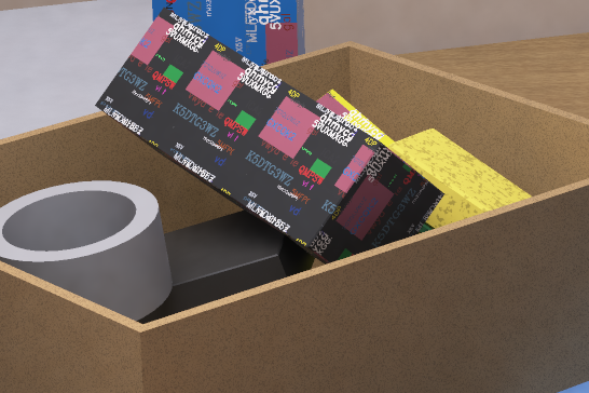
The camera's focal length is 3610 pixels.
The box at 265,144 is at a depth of 7 ft.
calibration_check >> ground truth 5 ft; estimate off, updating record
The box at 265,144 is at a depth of 5 ft.
